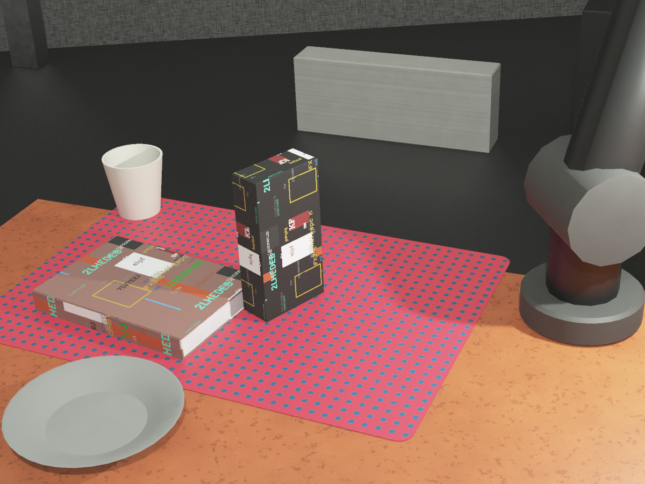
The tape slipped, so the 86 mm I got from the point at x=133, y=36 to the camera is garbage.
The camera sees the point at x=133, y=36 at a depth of 4576 mm.
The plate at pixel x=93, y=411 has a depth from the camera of 1044 mm.
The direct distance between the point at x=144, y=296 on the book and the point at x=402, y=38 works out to 3472 mm.
